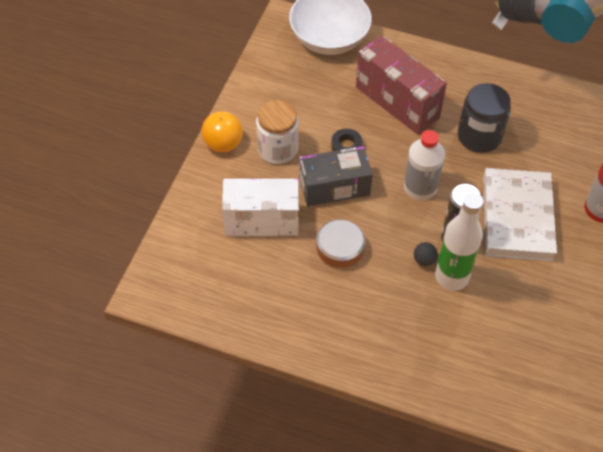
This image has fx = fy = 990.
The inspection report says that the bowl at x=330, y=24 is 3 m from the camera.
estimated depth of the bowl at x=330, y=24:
3 m
